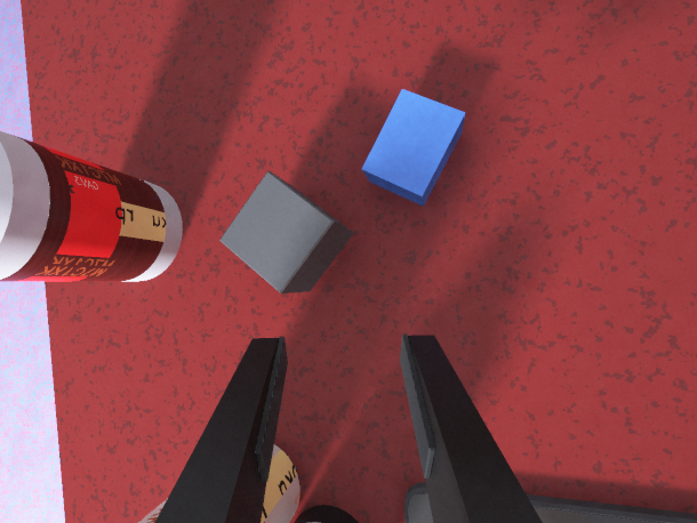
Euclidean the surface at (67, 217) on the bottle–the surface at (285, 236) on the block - 10 centimeters
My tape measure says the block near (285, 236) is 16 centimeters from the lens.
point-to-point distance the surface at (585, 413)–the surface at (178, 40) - 31 centimeters
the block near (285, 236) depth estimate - 16 centimeters
